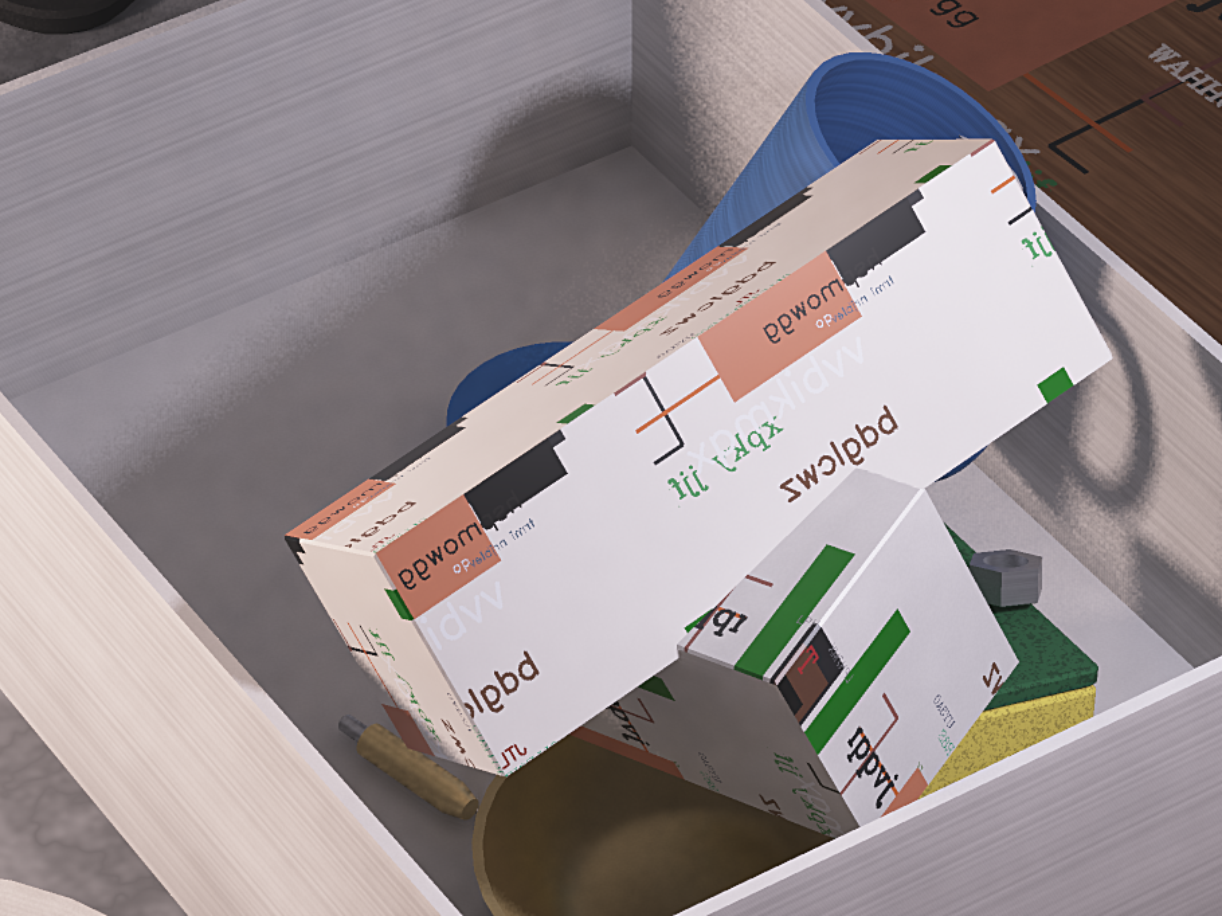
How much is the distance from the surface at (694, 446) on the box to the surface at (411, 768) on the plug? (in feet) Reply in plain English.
Measured point to point, the surface at (694, 446) on the box and the surface at (411, 768) on the plug are 0.6 ft apart.
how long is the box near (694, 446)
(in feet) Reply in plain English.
The true length of the box near (694, 446), not its pixel size, is 0.7 ft.
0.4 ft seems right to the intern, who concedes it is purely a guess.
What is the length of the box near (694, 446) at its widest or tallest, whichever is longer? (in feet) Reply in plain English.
Along its longest axis, the box near (694, 446) measures 0.7 ft.
